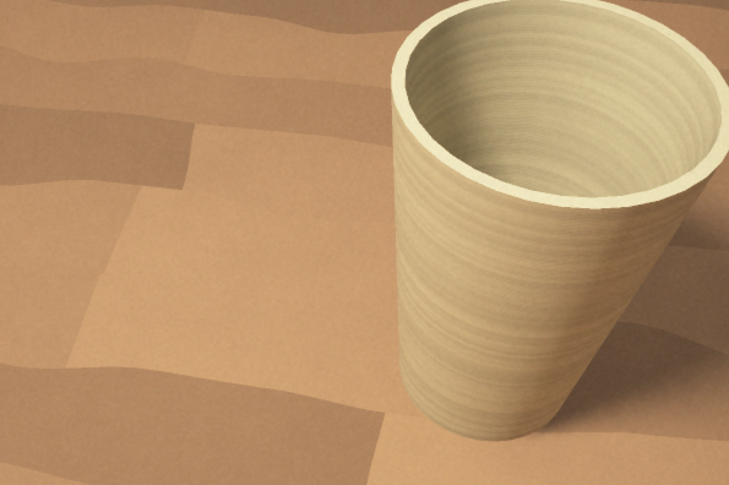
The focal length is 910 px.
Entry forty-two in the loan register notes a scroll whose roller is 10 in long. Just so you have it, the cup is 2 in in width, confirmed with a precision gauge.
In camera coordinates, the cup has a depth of 5.5 in.
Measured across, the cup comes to 2 in.
